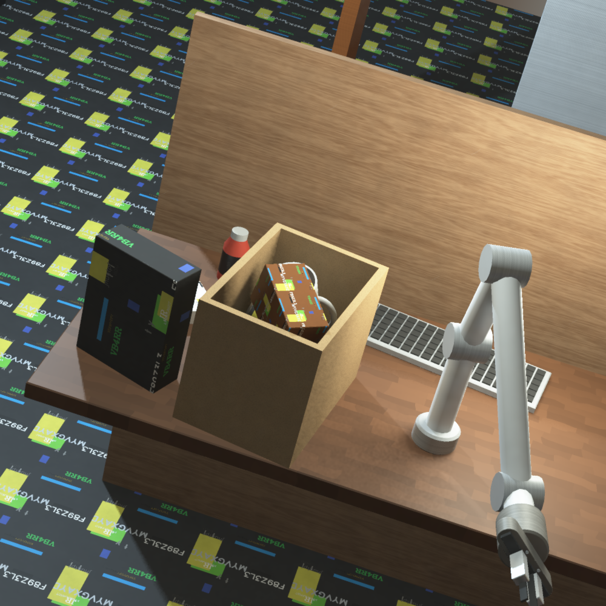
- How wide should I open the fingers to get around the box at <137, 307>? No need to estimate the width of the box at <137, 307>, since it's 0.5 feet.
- 0.5 feet
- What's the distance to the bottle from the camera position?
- 7.4 feet
